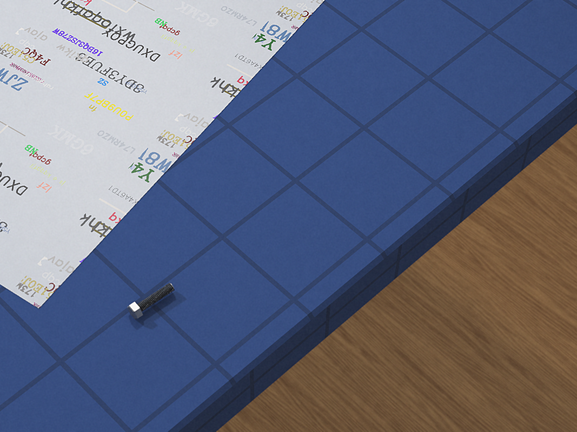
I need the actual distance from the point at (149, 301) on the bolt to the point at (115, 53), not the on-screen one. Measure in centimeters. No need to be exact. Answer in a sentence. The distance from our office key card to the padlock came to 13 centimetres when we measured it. Measured point to point, the point at (149, 301) on the bolt and the point at (115, 53) are 14 centimetres apart.
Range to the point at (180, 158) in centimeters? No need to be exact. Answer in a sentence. The scene depth at the point at (180, 158) is 56 centimetres.
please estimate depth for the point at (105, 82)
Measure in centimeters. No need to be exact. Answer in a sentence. The z-distance from the camera to the point at (105, 82) is 59 centimetres.
